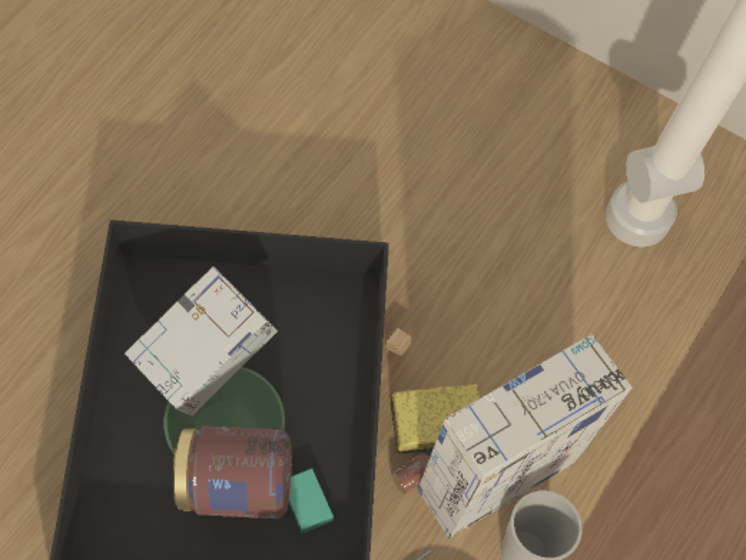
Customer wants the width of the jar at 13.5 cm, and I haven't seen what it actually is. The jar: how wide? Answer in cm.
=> about 10.9 cm
